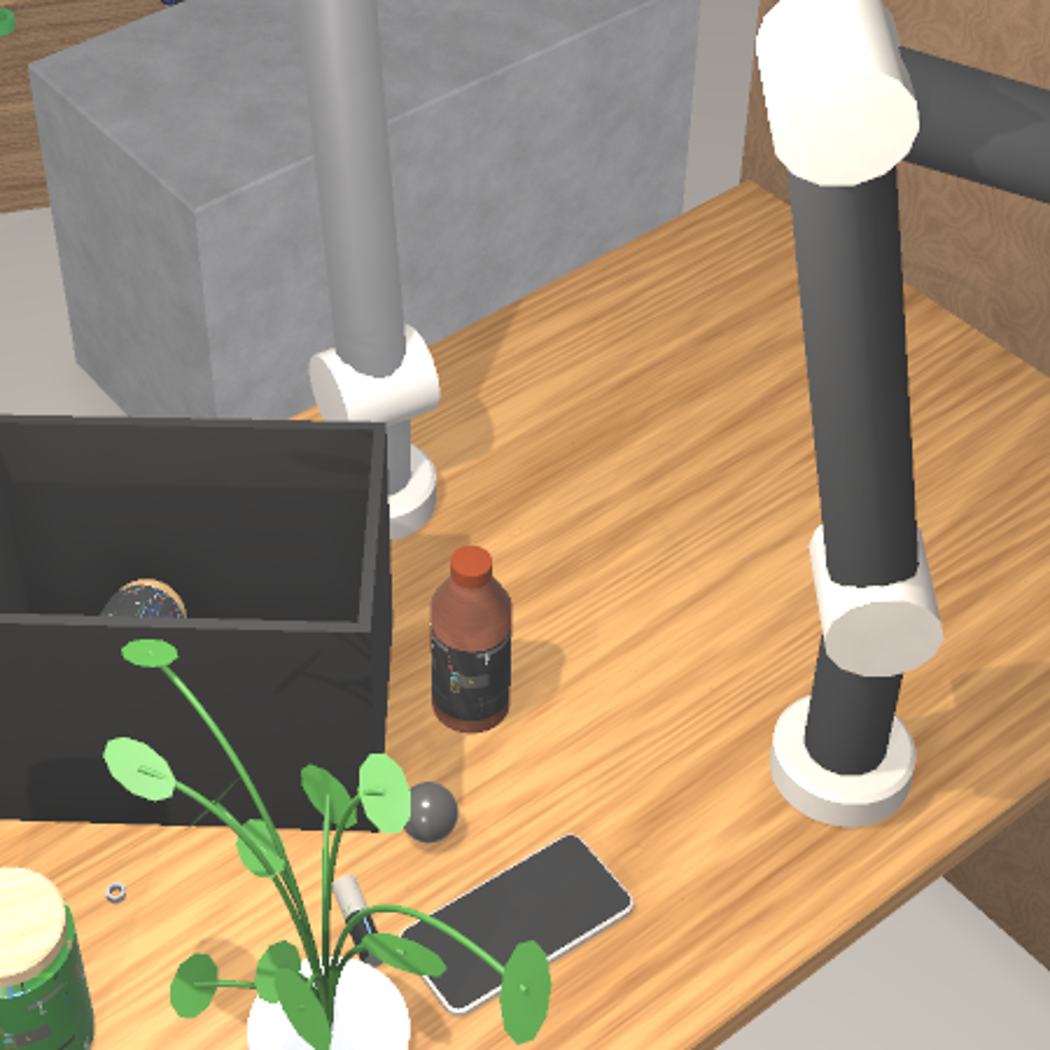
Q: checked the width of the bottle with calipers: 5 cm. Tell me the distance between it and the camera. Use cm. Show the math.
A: Actual size = 5.0 cm (from the question)
Edge pixels: (432, 639), (509, 639)
Apparent size = 509 - 432 = 77 px
Focal length ≈ 2070 px
Distance from the camera = focal length * actual size / apparent size = 2070 * 5.0 / 77 = 134.4 cm
